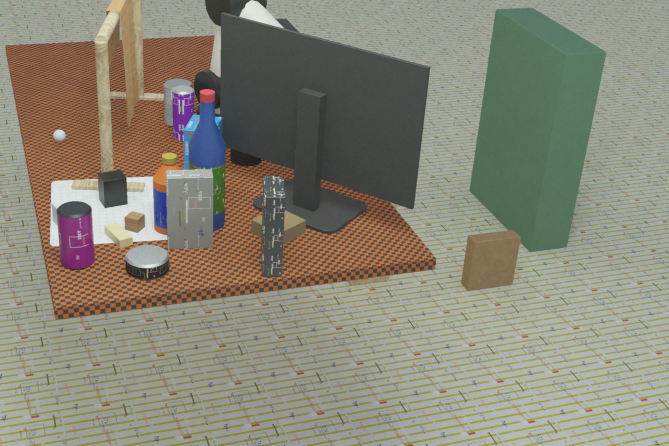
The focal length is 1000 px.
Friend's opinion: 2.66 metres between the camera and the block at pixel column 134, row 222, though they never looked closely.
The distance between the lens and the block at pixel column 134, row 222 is 2.07 metres.
